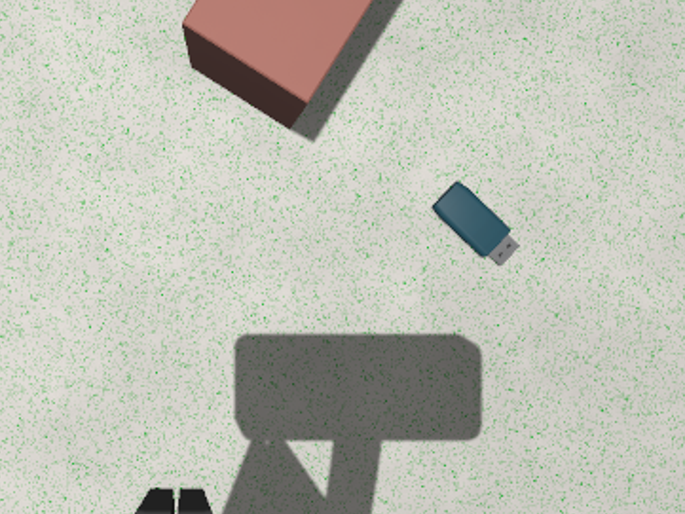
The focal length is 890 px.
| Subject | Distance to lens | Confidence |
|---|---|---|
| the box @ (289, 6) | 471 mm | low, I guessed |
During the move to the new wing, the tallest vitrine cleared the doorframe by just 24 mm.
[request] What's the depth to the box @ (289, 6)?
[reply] 346 mm
